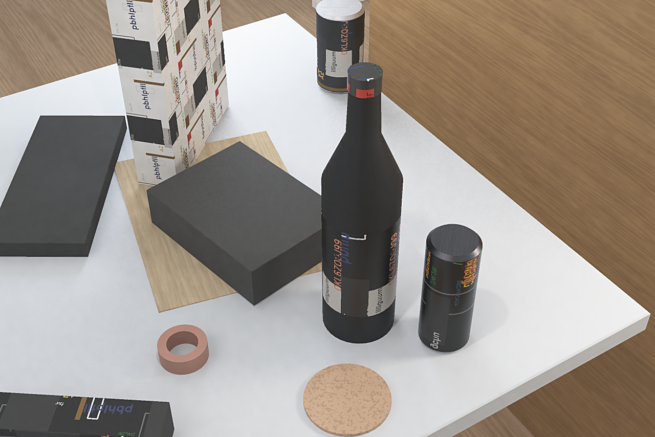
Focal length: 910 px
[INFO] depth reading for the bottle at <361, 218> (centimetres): 82.6
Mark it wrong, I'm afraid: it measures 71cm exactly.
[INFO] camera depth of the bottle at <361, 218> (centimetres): 71
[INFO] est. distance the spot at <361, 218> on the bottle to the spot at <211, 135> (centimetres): 38.1
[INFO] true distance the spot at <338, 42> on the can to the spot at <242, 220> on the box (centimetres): 29.8
